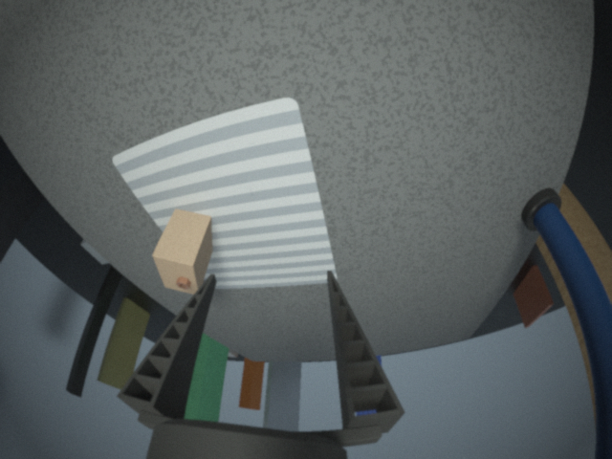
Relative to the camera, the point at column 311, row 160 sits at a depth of 29.7 centimeters.
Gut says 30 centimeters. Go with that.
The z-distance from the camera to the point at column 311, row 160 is 29.7 centimeters.
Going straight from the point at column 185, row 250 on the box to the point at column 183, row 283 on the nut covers 5 centimeters.
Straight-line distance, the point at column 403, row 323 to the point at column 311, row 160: 59.2 centimeters.
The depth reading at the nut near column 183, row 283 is 32.6 centimeters.
